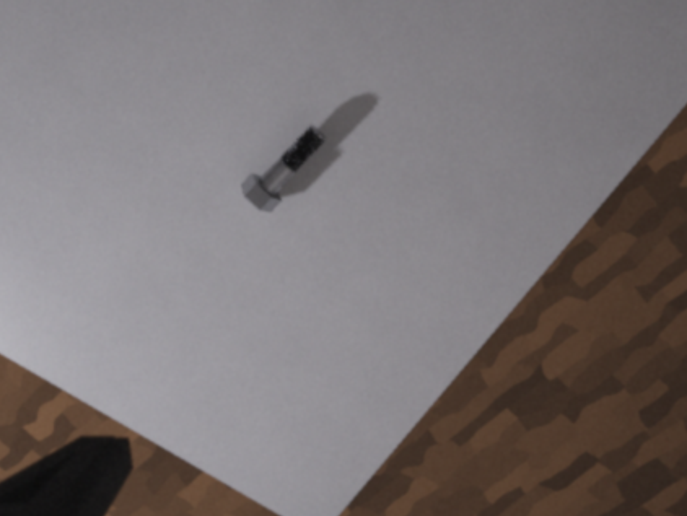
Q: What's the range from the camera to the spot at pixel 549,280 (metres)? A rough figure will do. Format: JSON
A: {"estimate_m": 0.35}
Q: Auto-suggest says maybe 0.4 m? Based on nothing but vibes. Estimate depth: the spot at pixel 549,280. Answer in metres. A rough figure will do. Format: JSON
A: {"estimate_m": 0.35}
